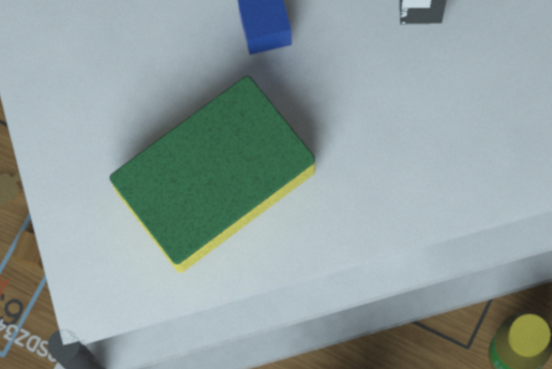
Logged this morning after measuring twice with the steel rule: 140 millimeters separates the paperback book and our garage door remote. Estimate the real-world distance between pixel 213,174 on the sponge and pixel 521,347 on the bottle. 322 millimeters
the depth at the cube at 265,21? 1030 millimeters
